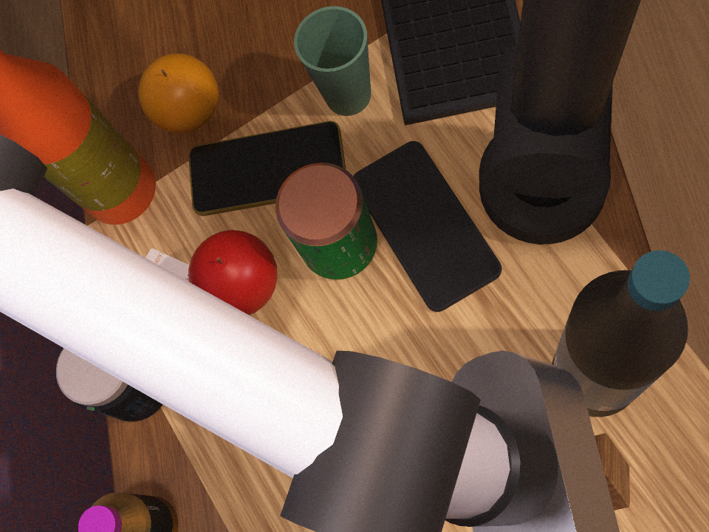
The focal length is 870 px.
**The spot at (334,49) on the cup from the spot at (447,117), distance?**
Around 12.7 cm.

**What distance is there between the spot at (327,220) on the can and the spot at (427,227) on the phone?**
Around 13 cm.

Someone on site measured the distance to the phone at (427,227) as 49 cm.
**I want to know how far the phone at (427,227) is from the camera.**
49 cm.

